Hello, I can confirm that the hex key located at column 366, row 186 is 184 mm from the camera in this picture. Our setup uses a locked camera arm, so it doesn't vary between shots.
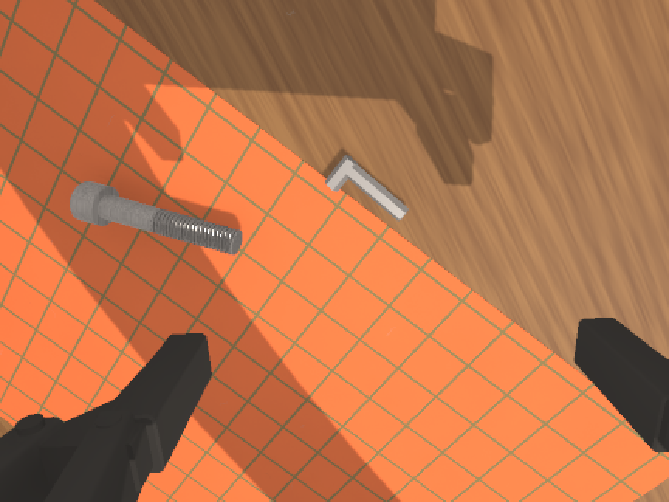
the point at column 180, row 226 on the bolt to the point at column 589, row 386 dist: 196 mm.
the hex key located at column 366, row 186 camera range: 184 mm.
